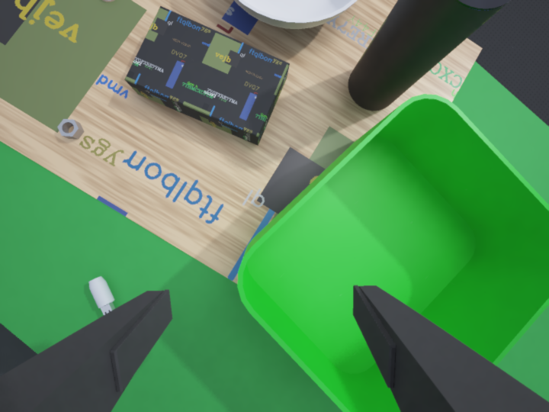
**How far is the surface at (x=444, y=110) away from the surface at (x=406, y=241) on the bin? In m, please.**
About 0.128 m, straight-line.

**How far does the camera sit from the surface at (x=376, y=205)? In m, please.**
Its depth is about 0.256 m.

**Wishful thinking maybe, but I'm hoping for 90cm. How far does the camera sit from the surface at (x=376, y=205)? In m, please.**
Maybe 0.256 m.

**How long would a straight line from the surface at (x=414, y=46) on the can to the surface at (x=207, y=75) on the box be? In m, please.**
0.165 m or so.

